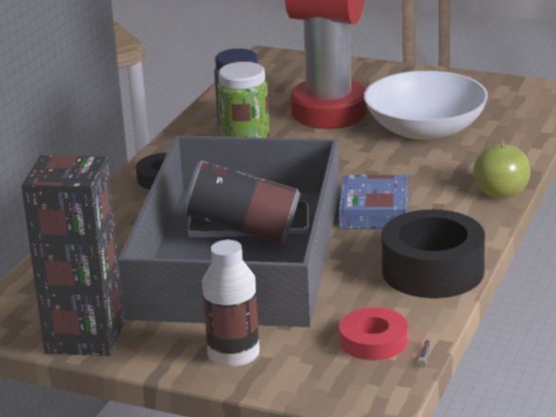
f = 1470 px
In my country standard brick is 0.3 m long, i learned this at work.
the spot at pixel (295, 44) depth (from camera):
3.9 m
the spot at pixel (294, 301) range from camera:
1.5 m
